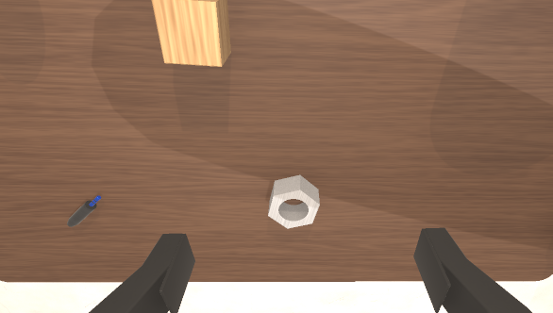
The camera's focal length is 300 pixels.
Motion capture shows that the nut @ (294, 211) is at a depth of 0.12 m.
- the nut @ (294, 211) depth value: 0.12 m
